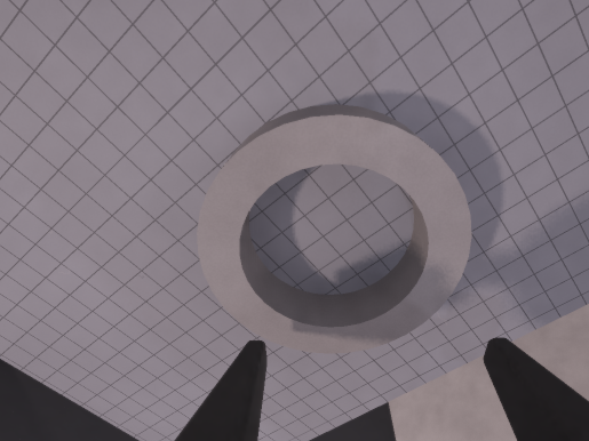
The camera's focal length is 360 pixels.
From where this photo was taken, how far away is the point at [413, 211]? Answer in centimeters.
about 15.9cm
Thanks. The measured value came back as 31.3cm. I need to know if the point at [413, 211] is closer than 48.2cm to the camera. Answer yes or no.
yes
